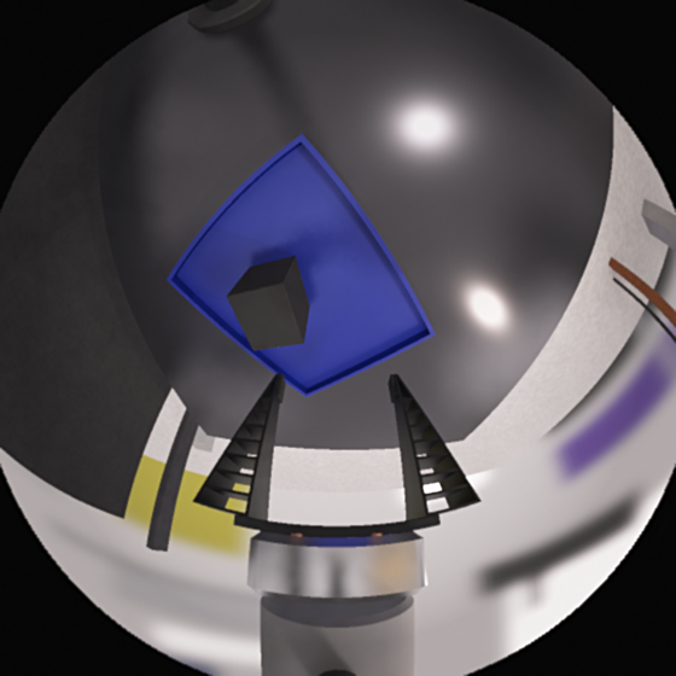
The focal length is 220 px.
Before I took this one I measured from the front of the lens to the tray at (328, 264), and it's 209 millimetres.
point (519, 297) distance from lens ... 231 millimetres
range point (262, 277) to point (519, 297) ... 314 millimetres
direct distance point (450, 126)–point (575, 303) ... 1687 millimetres
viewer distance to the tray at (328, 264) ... 209 millimetres
